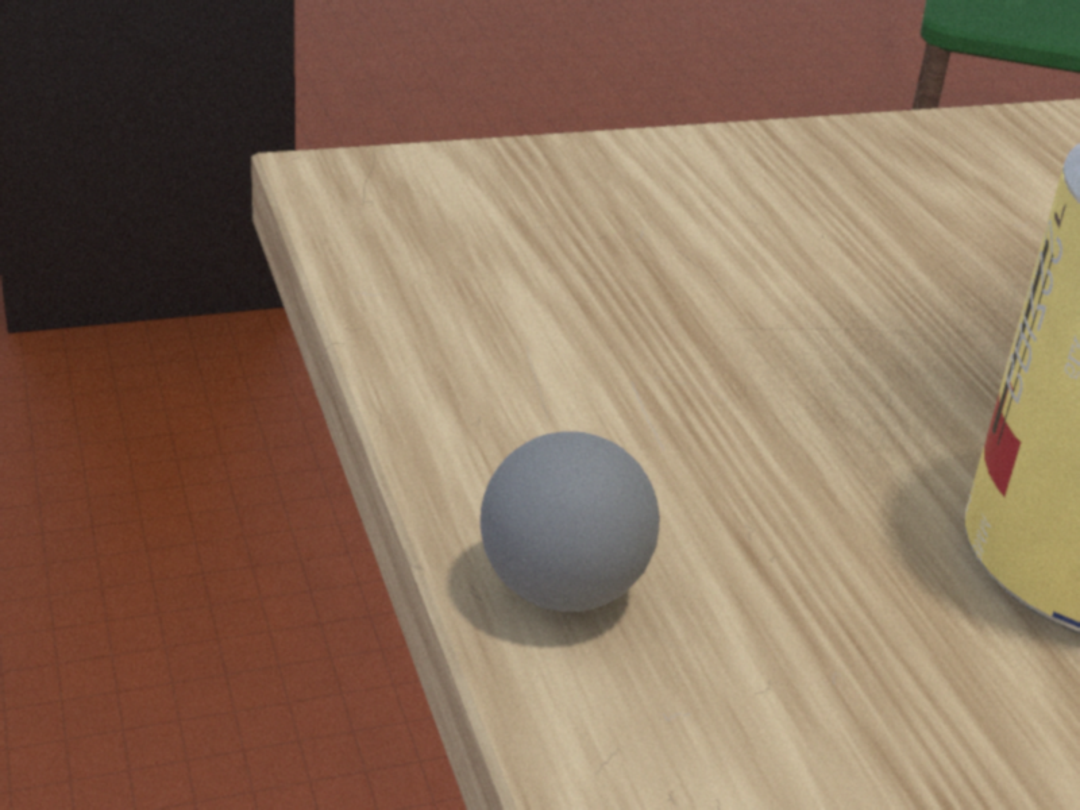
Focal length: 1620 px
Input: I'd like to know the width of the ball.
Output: 41 mm
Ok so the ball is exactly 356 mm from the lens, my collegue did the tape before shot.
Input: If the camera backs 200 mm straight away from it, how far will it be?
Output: 556 mm
